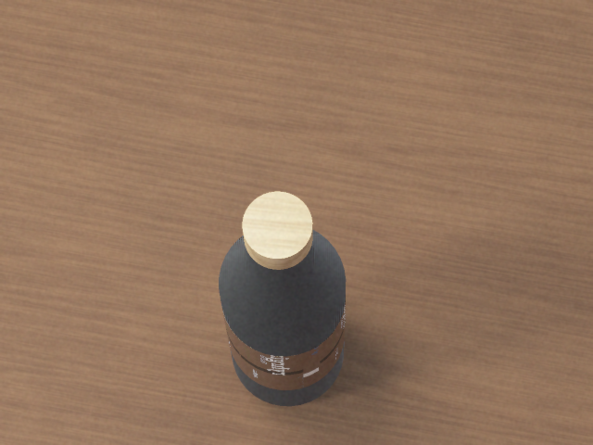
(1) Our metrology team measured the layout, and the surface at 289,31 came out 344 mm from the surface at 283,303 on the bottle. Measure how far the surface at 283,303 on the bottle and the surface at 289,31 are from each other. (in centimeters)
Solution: The straight-line distance between the surface at 283,303 on the bottle and the surface at 289,31 is 34.4 cm.
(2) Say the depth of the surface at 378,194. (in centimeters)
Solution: The camera is separated from the surface at 378,194 by 144.7 cm.
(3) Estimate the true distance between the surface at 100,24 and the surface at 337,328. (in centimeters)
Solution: The straight-line distance between the surface at 100,24 and the surface at 337,328 is 34.5 cm.
